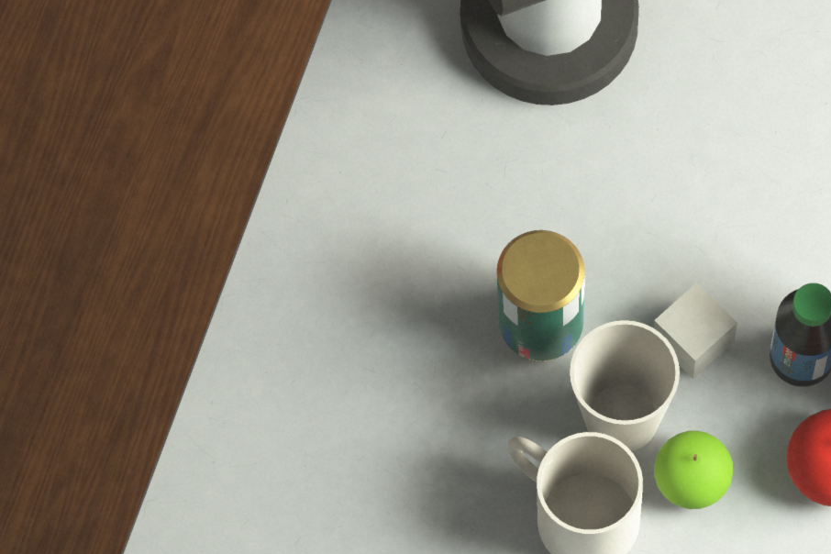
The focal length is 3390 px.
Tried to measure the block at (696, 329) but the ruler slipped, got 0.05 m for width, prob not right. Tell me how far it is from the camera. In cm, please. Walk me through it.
Actual size ~ 4.9 cm
Edge pixels: (674, 348), (720, 306)
Apparent size = sqrt((720 - 674)**2 + (348 - 306)**2) = 62 px
Distance = focal length * actual size / apparent size = 3390 * 4.9 / 62 = 267.9 cm
